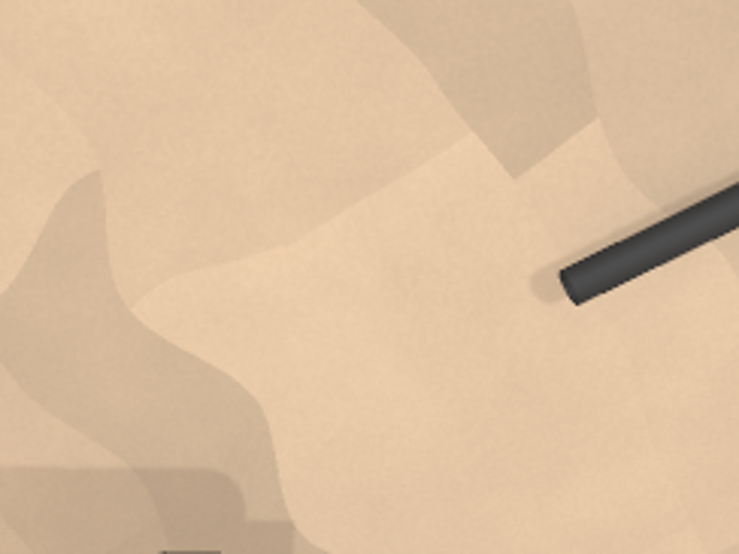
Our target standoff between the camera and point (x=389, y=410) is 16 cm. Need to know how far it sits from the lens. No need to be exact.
12 cm
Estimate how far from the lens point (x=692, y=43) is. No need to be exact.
12 cm
